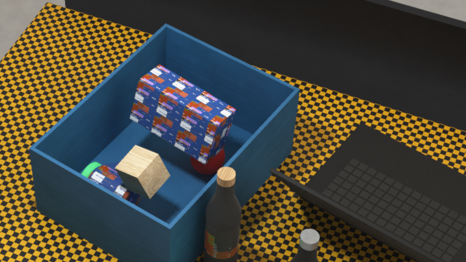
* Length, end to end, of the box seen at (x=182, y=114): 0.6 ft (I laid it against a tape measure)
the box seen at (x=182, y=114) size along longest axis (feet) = 0.6
